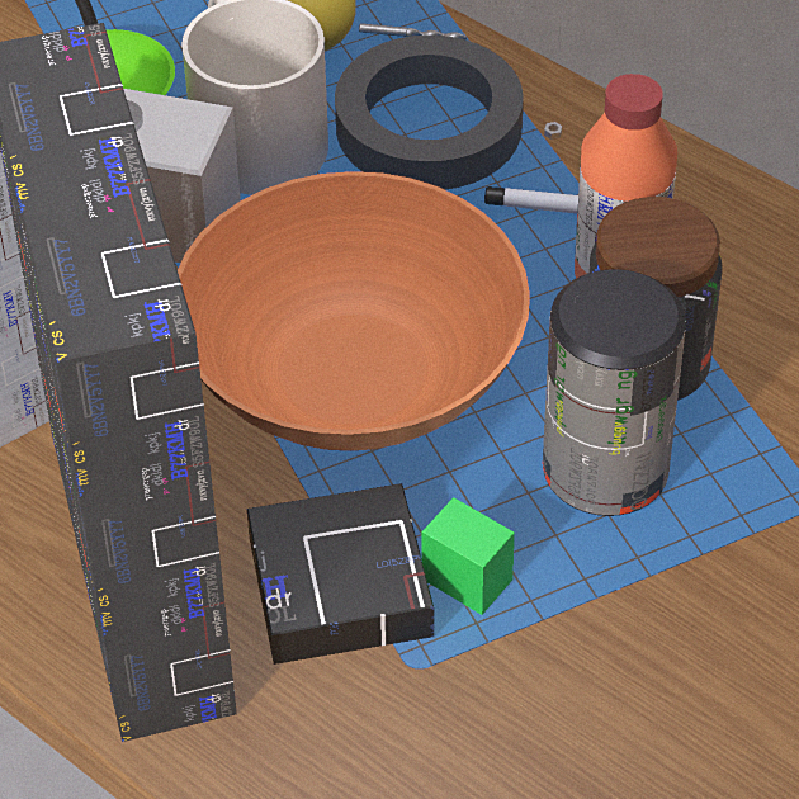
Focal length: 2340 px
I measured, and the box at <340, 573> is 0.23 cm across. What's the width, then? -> It looks closer to 8 cm, so I'd double-check that 0.23 cm.
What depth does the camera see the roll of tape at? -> 143.1 cm
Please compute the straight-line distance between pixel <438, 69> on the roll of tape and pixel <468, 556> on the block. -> 39 cm
